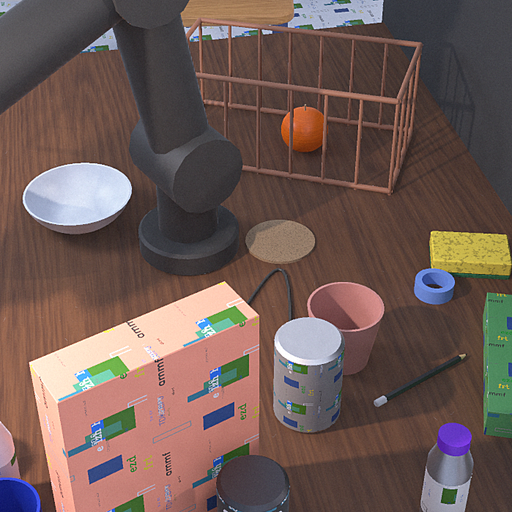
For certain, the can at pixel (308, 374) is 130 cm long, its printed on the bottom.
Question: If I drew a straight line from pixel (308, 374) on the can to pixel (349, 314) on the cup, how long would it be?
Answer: Looks like 174mm.

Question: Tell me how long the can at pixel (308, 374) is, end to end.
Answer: It looks closer to 126mm, so I'd double-check that 130 cm.

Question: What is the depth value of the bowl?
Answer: It's roughly 1507mm from the lens.

